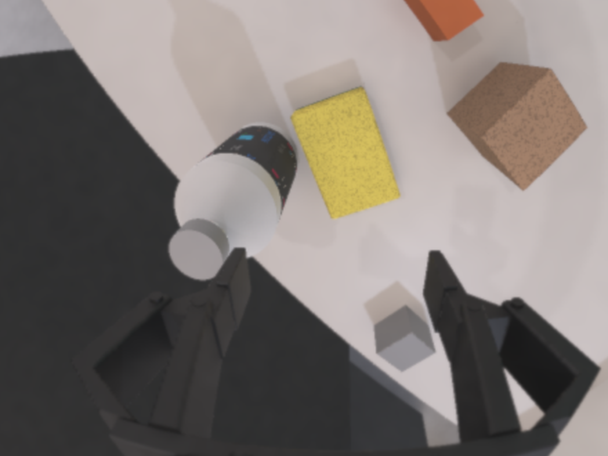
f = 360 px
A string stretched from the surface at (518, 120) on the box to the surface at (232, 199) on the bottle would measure 7.5 inches.
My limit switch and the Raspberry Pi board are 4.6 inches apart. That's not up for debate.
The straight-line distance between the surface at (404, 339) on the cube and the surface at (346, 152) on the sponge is 8 inches.
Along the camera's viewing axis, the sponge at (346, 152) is 11.4 inches out.
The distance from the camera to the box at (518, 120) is 8 inches.
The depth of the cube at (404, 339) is 14.1 inches.
